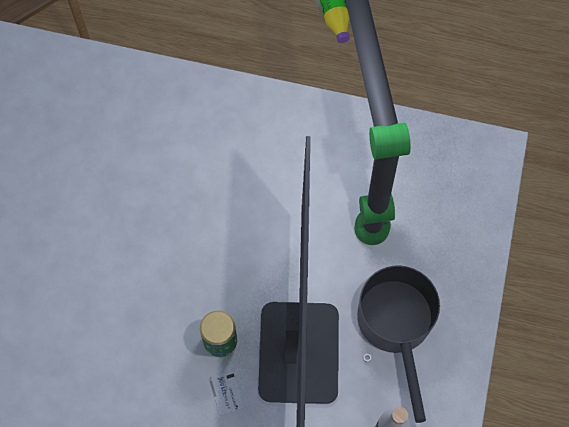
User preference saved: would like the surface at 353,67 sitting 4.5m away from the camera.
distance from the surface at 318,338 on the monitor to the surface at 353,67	1.46m
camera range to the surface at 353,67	3.3m
